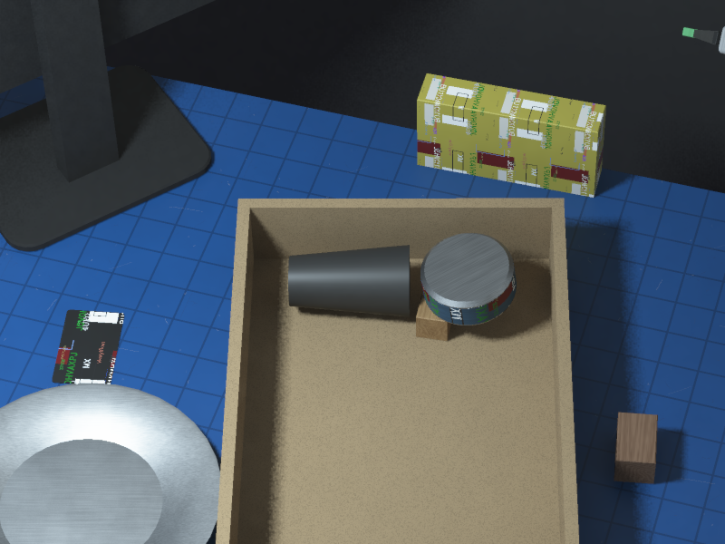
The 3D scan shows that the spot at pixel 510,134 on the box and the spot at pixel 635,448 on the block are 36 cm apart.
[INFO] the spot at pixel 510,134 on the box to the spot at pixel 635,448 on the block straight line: 36 cm
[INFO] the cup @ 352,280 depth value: 236 cm
